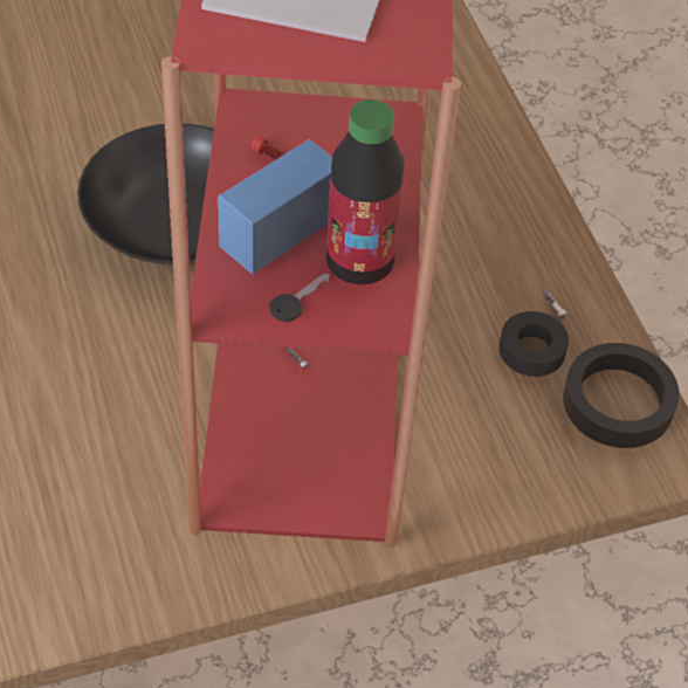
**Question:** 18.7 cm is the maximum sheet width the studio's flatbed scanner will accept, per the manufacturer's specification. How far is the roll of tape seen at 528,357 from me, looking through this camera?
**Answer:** approximately 145.3 cm

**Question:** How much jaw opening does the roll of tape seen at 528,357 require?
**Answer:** approximately 6 cm

